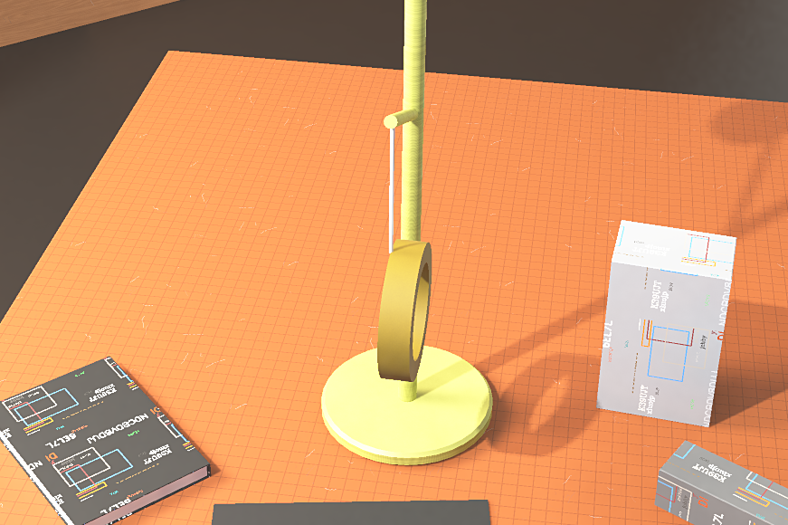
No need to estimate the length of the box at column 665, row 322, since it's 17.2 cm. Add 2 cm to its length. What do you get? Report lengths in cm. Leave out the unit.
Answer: 19.2
